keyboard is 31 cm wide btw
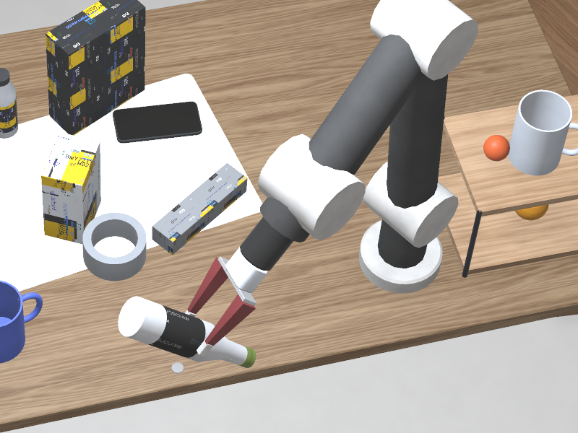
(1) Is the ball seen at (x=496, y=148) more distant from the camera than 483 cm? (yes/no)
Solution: No
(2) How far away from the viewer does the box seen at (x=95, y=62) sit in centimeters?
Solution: 345
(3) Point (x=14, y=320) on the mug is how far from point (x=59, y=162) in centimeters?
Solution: 28
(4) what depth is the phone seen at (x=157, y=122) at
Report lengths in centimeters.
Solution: 357
